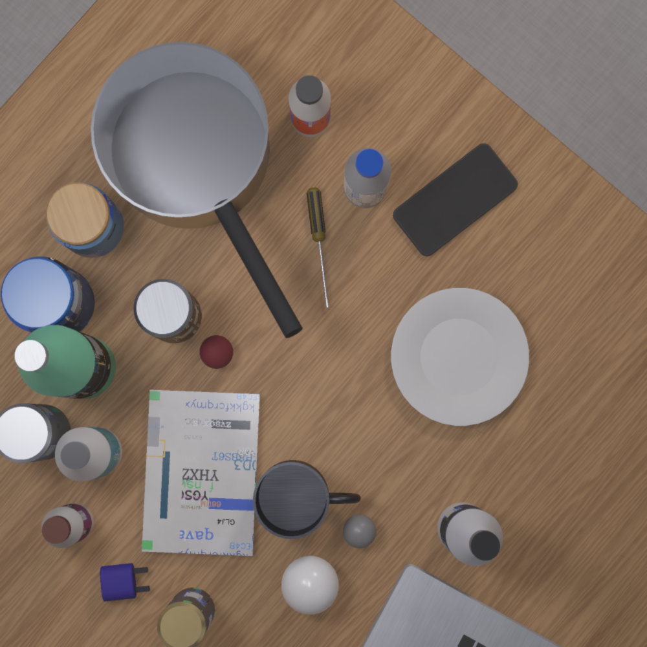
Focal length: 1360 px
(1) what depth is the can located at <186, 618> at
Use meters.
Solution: 1.48m.
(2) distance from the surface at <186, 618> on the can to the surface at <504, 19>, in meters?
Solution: 1.52m.
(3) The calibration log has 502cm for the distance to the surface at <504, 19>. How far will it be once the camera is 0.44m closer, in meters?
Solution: 4.58m.
